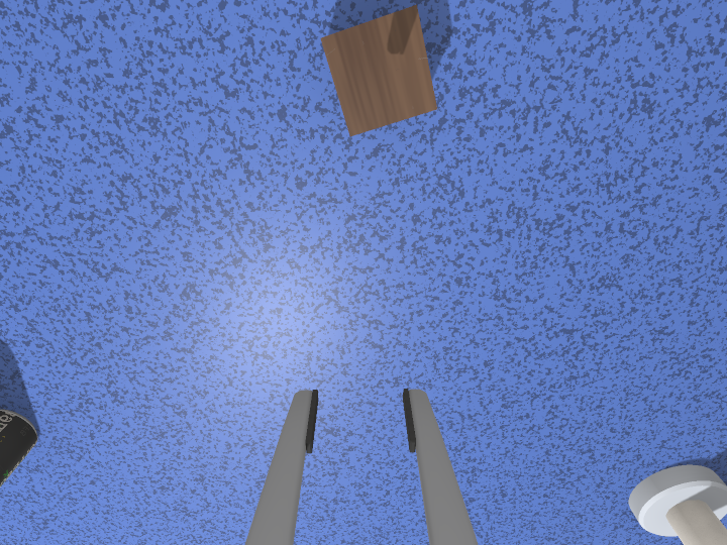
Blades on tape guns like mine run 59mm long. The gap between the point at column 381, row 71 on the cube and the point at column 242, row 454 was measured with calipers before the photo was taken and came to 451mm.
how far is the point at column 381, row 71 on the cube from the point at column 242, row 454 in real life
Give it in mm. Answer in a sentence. A string stretched from the point at column 381, row 71 on the cube to the point at column 242, row 454 would measure 451mm.
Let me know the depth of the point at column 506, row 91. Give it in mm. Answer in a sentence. The z-distance from the camera to the point at column 506, row 91 is 307mm.
